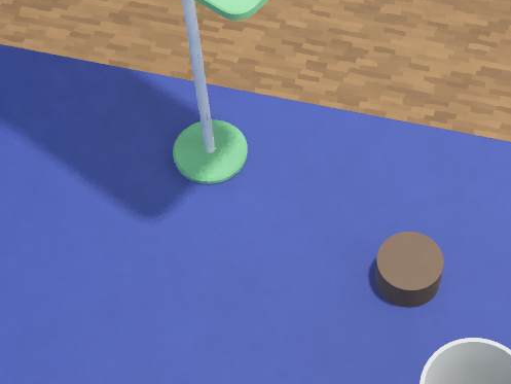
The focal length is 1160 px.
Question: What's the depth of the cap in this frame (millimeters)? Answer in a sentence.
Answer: The cap sits 908 mm from the camera.

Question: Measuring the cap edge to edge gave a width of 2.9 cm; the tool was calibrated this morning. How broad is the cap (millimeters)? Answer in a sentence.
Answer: The physical width of the cap comes out to 29 mm.

